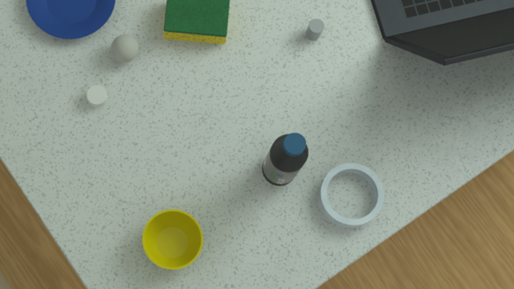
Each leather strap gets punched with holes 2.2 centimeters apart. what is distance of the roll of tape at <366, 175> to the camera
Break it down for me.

Actual size ≈ 9.8 cm
Edge pixels: (328, 218), (374, 172)
Apparent size = √((374 - 328)² + (218 - 172)²) = 65 px
Focal length ≈ 870 px
Distance from the camera = focal length · actual size / apparent size = 870 · 9.8 / 65 = 131.2 cm
